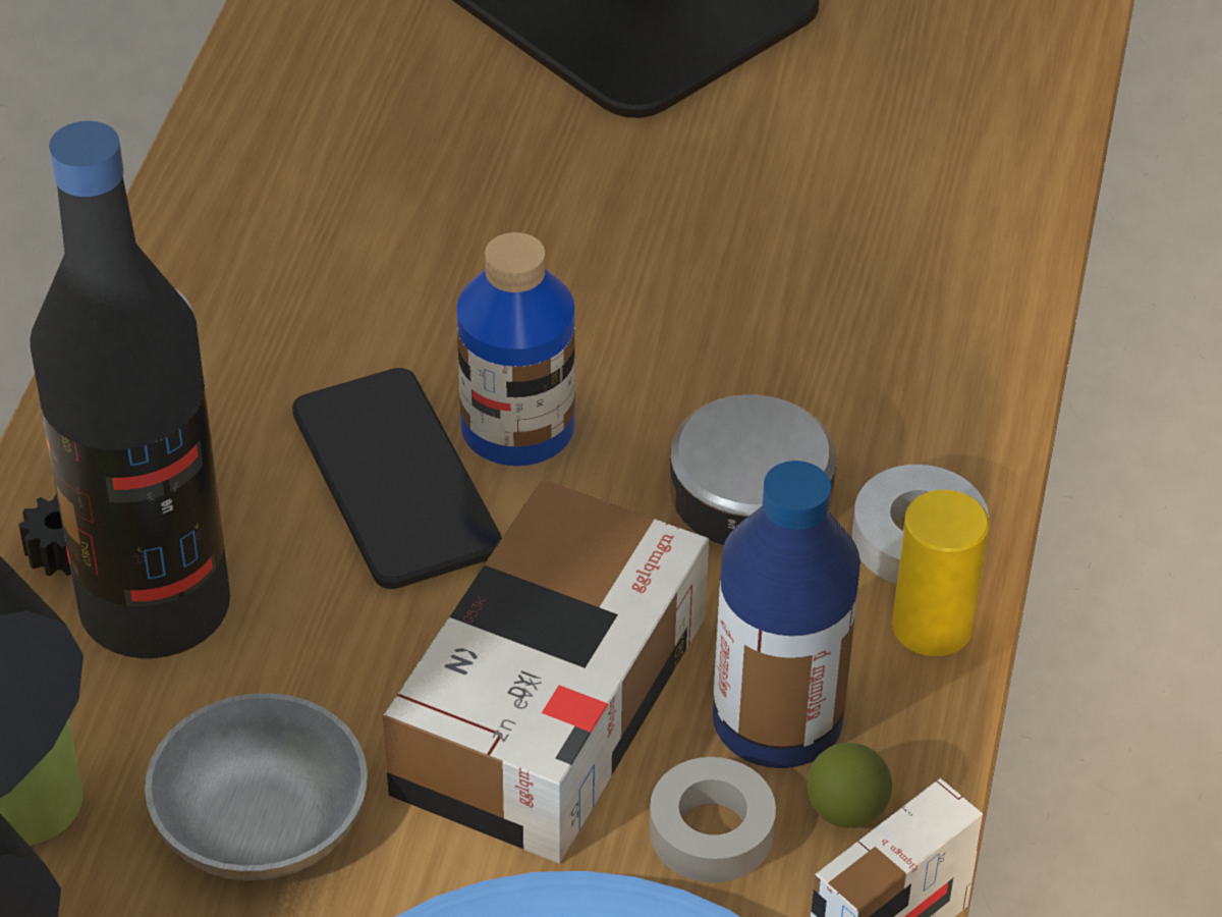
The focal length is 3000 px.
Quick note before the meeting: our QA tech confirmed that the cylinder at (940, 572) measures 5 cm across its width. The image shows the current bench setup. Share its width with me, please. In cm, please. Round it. 5 cm
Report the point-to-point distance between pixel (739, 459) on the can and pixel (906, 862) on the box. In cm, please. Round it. 37 cm
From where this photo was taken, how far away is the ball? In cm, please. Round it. 179 cm
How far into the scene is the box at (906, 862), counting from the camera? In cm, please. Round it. 170 cm
